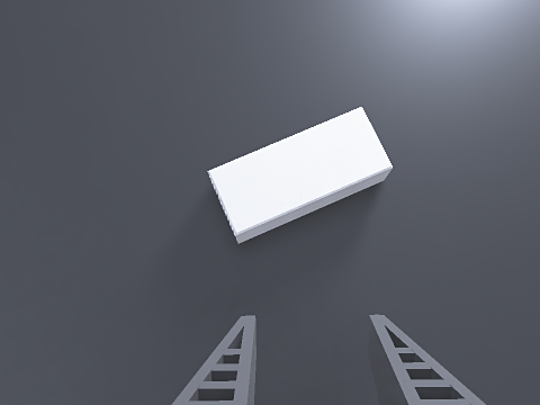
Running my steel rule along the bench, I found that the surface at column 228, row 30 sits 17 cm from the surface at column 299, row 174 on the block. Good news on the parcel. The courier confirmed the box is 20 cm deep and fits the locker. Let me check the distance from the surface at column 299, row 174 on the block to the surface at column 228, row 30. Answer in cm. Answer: 17
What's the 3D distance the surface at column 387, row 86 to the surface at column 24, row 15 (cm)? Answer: 34.6
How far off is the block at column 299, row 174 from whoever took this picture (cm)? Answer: 47.3
